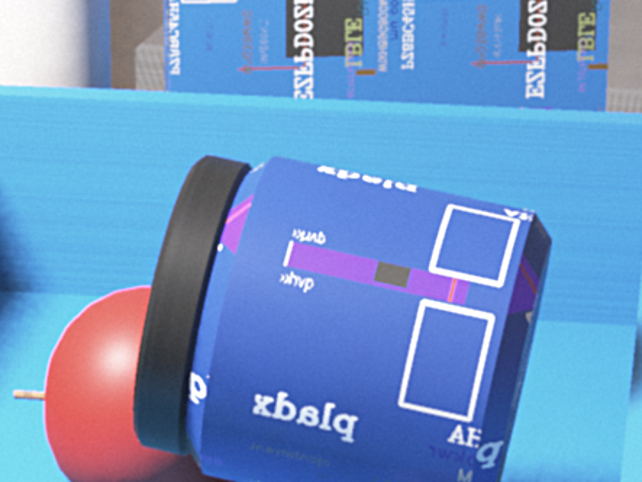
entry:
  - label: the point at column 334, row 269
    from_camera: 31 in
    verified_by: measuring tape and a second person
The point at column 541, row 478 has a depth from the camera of 37 in.
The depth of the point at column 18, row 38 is 43 in.
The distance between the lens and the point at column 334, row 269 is 31 in.
